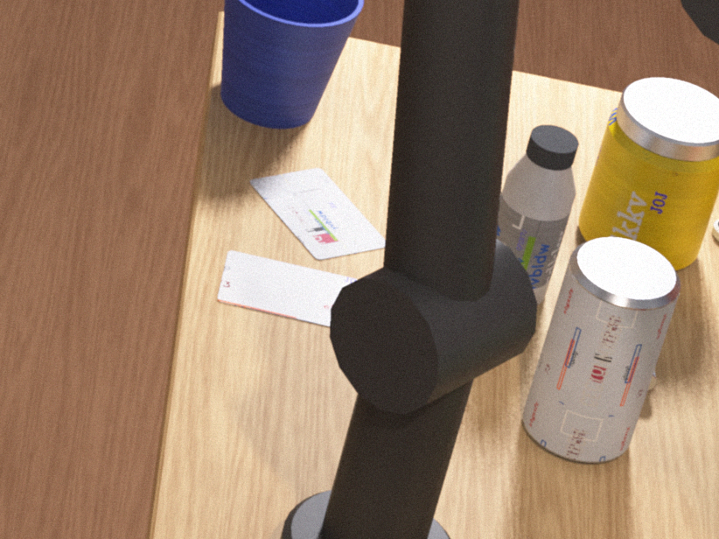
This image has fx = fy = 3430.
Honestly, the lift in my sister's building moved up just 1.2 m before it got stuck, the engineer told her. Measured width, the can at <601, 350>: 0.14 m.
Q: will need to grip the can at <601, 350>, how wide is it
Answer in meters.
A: 0.14 m.
